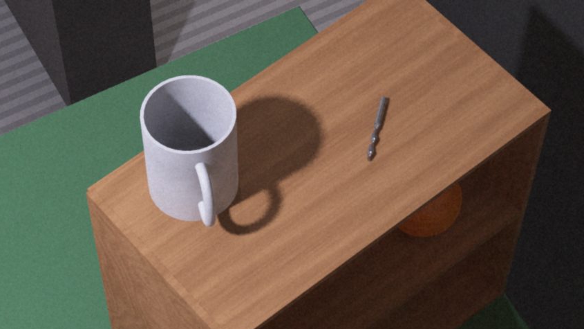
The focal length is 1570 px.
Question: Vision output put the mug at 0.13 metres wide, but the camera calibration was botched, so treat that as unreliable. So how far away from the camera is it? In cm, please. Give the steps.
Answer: Real size ≈ 8.4 cm
Edges: (144, 153), (237, 149)
Size in pixels = √((237 − 144)² + (153 − 149)²) = 93 px
Depth = focal length × real size ÷ size in pixels = 1570 × 8.4 ÷ 93 = 141.8 cm
